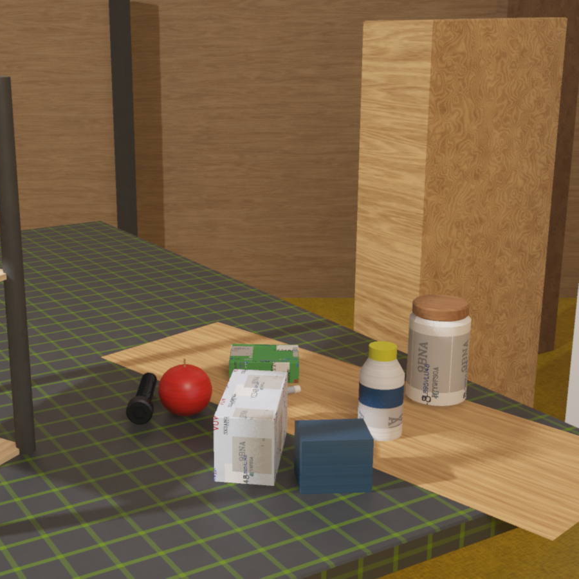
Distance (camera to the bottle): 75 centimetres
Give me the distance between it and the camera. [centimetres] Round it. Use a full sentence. The distance between the lens and the bottle is 75 centimetres.
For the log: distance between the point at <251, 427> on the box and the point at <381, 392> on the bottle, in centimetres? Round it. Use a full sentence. The vector from the point at <251, 427> on the box to the point at <381, 392> on the bottle has a length of 13 centimetres.
